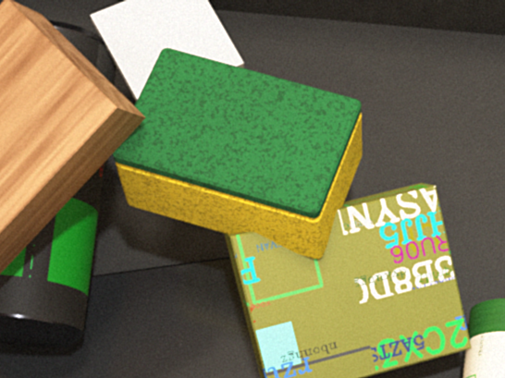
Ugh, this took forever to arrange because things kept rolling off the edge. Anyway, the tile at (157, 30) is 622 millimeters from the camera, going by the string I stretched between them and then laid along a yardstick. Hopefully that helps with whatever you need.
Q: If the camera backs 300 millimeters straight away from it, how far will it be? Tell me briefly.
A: That would be 922 millimeters.
